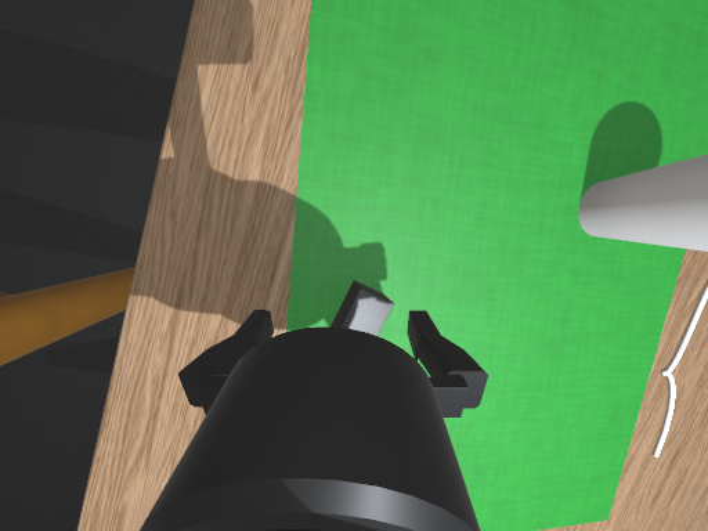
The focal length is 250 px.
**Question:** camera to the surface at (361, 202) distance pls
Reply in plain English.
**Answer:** The camera is 0.185 meters from the surface at (361, 202).

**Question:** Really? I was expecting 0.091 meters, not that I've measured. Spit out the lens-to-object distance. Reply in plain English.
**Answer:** That's 0.185 meters.

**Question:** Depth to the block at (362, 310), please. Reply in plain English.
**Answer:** It's roughly 0.169 meters from the lens.

